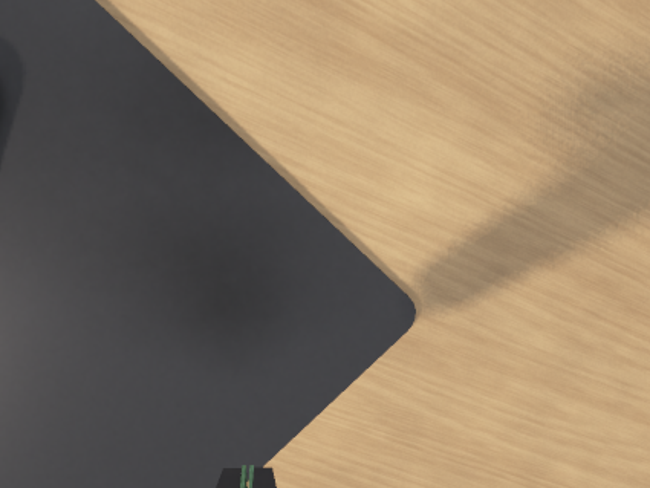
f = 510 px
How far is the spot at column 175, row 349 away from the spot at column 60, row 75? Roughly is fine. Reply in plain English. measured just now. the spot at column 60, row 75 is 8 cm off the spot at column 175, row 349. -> Straight line: 8 cm.
